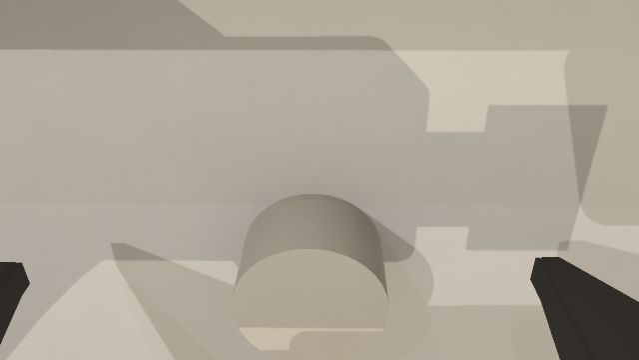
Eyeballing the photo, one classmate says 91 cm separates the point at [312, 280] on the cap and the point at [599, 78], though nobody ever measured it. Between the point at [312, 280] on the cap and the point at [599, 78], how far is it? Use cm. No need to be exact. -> Close to 7 cm.
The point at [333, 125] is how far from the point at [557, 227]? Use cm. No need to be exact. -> They're about 6 cm apart.
